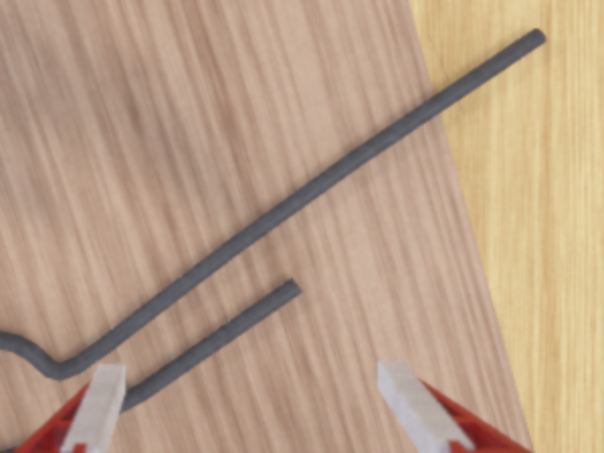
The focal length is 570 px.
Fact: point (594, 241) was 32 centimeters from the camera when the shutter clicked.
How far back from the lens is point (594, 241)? 32 centimeters.
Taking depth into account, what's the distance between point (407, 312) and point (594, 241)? About 9.9 centimeters.
